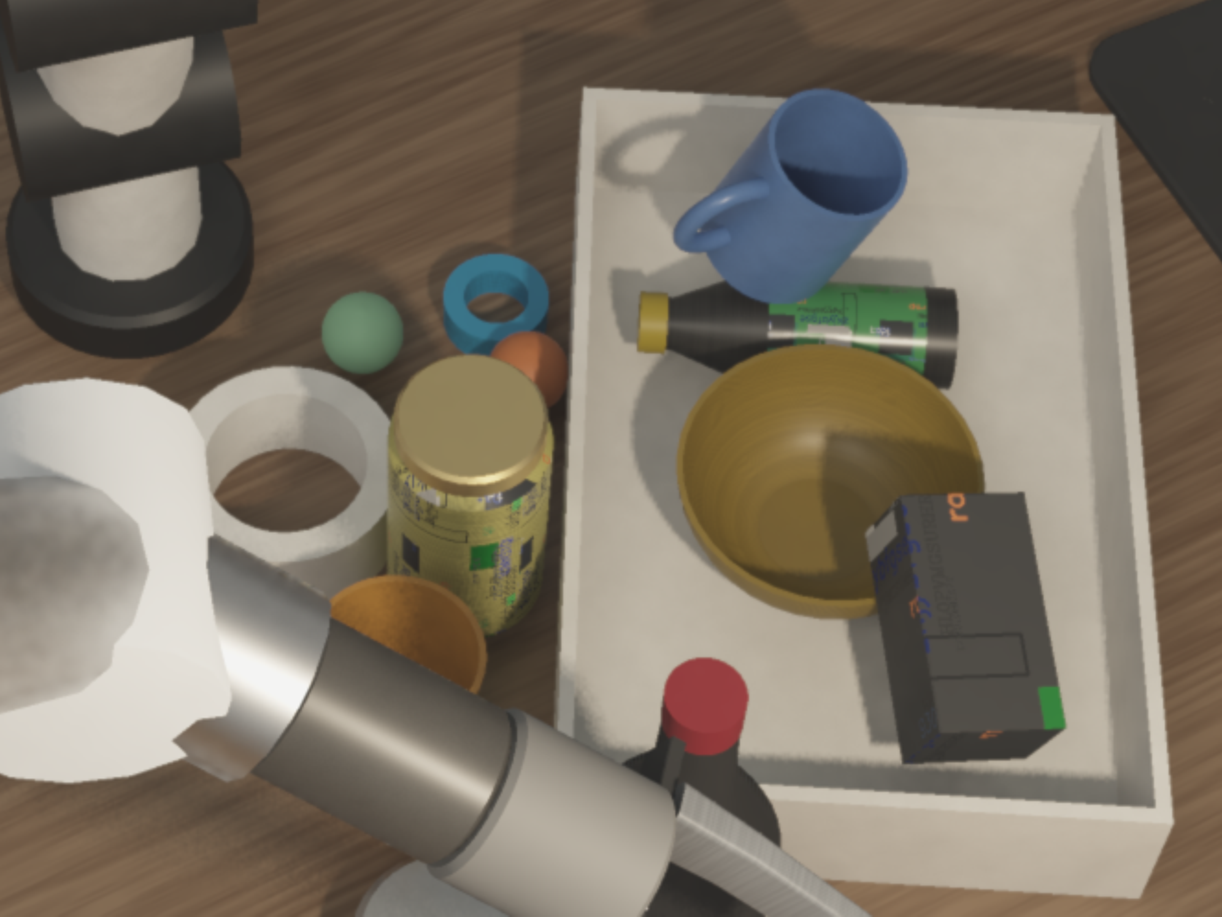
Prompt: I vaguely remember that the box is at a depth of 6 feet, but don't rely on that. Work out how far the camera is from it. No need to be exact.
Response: About 4 feet

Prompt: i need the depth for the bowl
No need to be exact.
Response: About 5 feet

